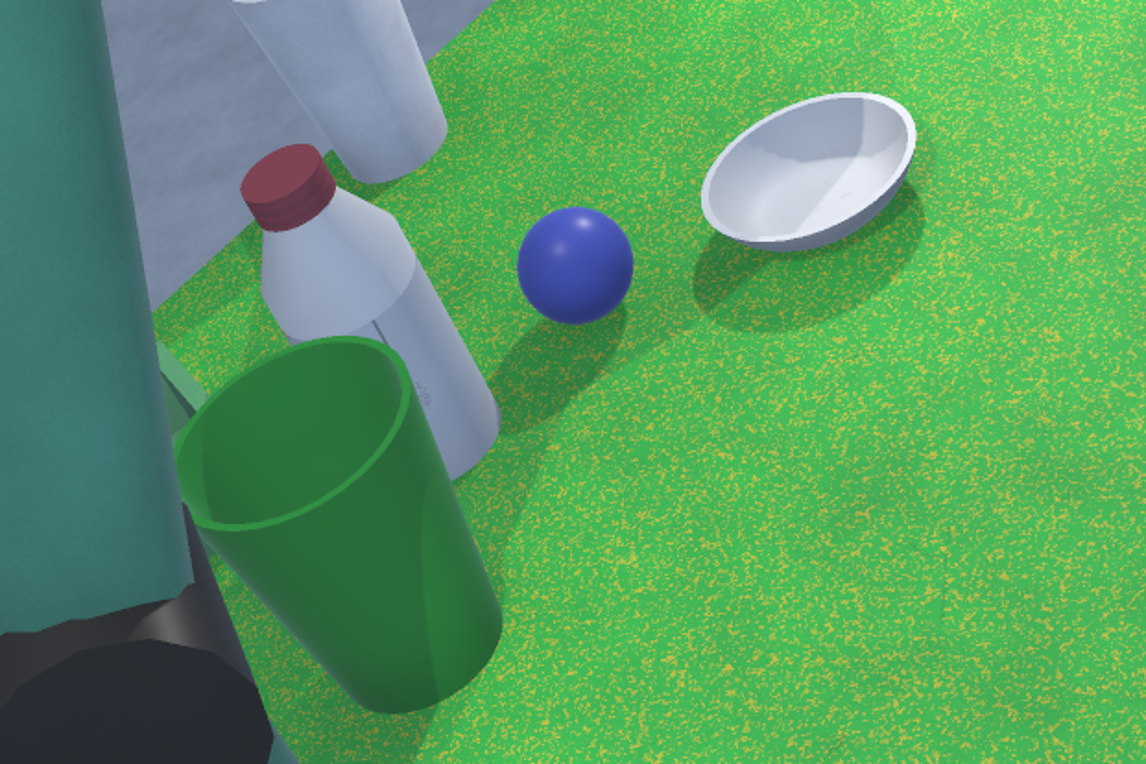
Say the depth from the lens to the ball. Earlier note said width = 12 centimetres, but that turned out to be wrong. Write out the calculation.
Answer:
Physical size ≈ 4.1 cm
Opposite edges: (534, 307), (615, 226)
Apparent size = √((615 − 534)² + (307 − 226)²) = 115 px
Focal length ≈ 2620 px
Distance from the camera = focal length × physical size ÷ apparent size = 2620 × 4.1 ÷ 115 = 93.4 cm
